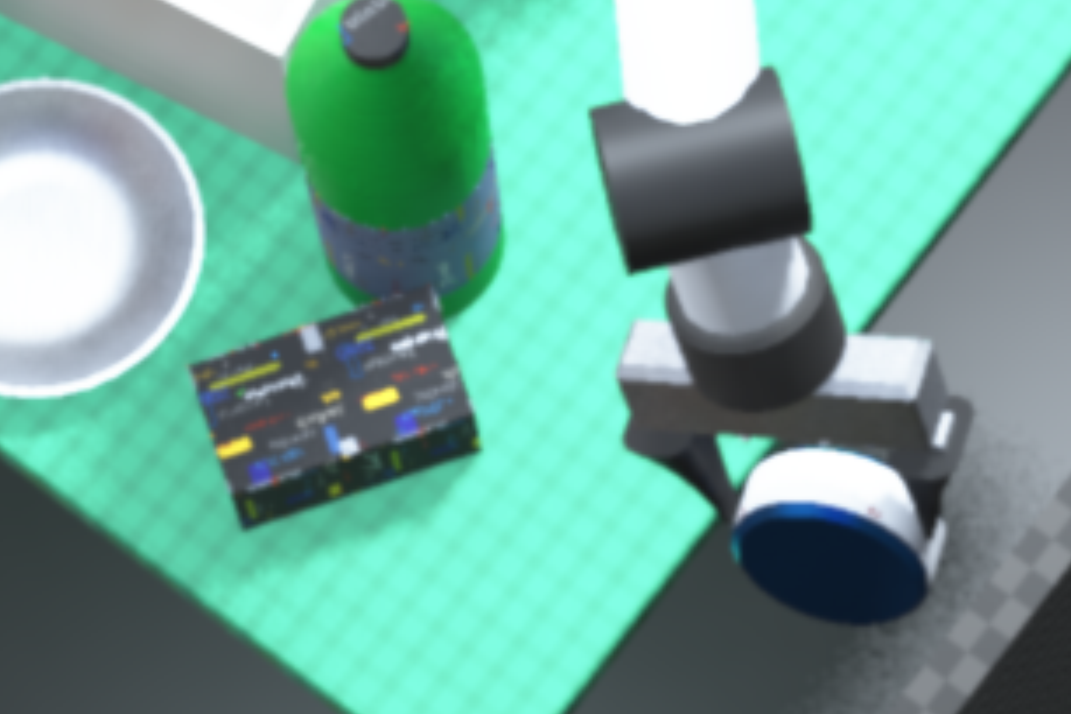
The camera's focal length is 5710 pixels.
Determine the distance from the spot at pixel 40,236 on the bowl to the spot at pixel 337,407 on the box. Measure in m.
around 0.19 m
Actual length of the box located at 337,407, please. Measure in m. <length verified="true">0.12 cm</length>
That 0.12 cm doesn't fit this picture. I'd estimate 0.12 m.
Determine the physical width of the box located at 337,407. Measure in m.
around 0.08 m
